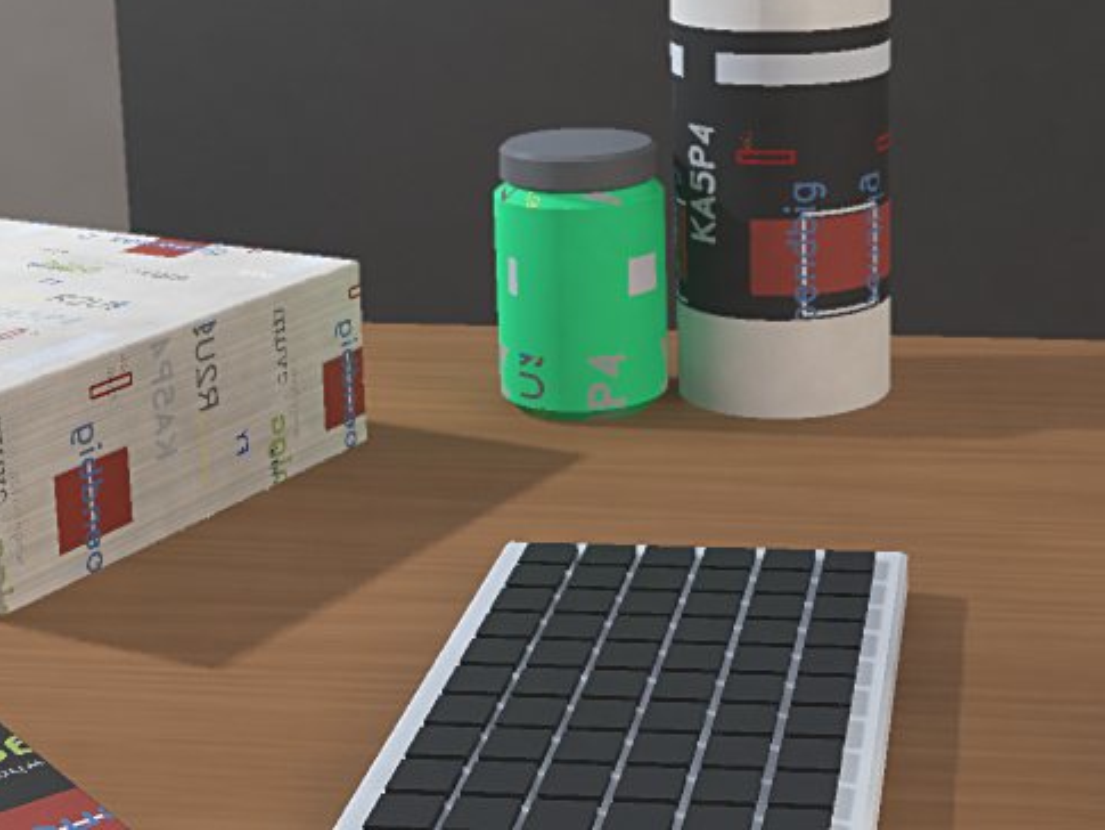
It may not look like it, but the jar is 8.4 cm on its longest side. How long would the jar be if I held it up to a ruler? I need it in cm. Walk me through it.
True size = 8.4 cm (your figure)
So the length is 8.4 cm.
